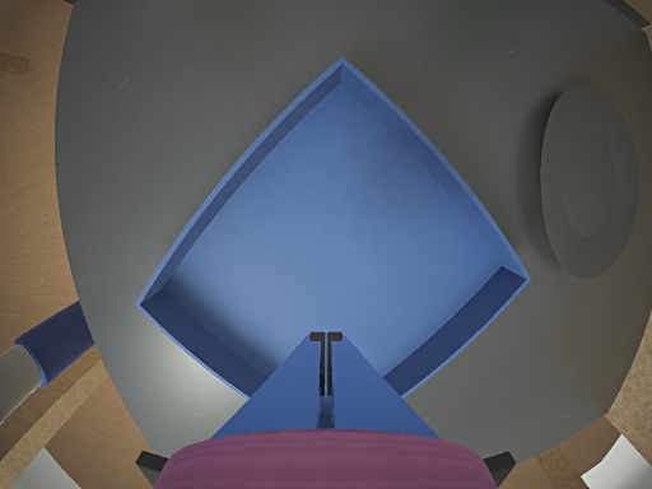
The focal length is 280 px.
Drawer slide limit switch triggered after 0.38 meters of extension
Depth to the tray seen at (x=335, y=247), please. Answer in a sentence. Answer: It's 0.204 meters away.
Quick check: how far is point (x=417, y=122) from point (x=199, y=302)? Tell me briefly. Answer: About 0.224 meters.
